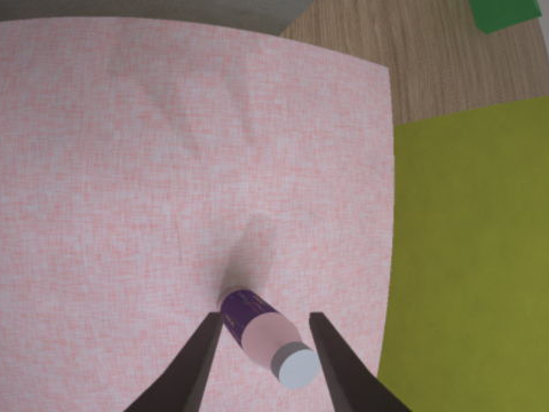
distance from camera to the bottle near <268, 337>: 201 mm
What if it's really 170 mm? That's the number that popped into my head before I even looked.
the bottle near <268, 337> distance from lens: 201 mm
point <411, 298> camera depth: 705 mm
